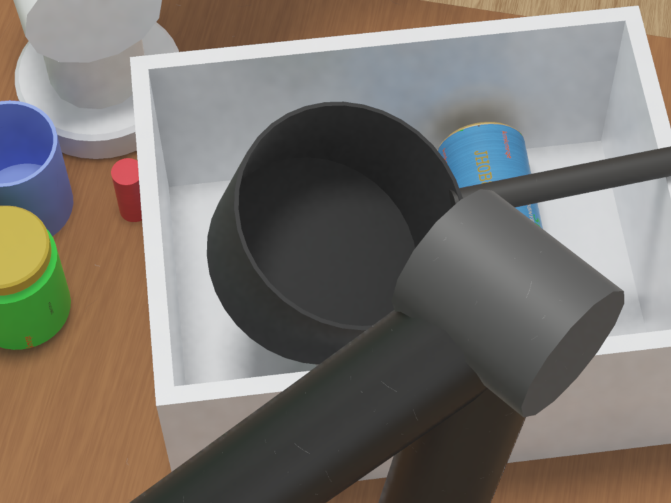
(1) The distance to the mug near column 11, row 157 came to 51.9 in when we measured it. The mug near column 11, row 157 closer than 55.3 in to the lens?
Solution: yep
